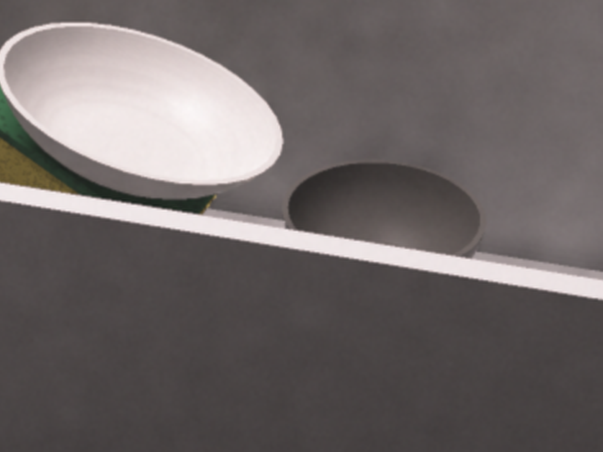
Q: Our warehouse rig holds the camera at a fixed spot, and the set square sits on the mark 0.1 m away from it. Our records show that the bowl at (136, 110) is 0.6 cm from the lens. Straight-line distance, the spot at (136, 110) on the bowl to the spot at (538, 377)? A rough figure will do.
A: Roughly 0.26 m
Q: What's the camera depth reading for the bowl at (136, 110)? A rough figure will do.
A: 0.6 cm can't be right. It looks like about 0.6 m.
